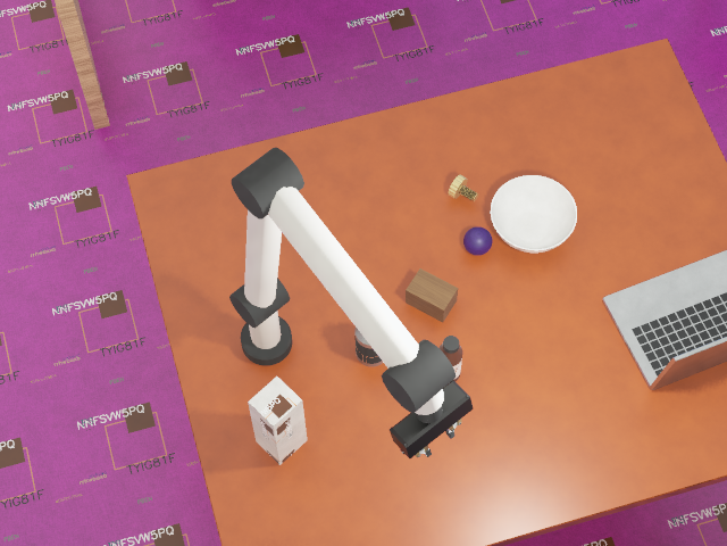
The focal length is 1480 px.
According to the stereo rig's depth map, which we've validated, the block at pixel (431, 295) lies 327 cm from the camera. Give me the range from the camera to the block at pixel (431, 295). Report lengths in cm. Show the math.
Depth = 327.0 cm (as stated)
Answer: 327.0 cm
